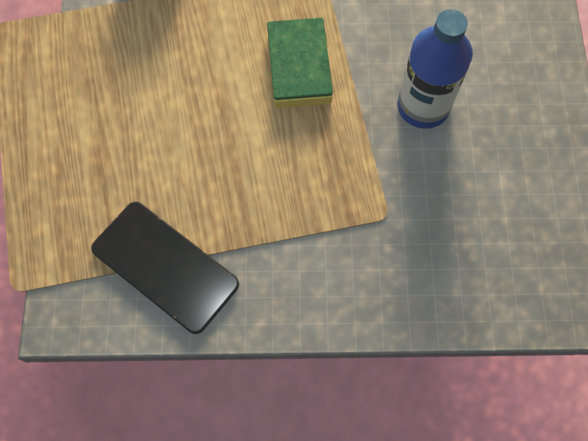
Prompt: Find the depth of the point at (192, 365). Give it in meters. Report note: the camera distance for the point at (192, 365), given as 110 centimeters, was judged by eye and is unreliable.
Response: 1.358 m

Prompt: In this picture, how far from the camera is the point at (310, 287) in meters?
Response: 0.737 m

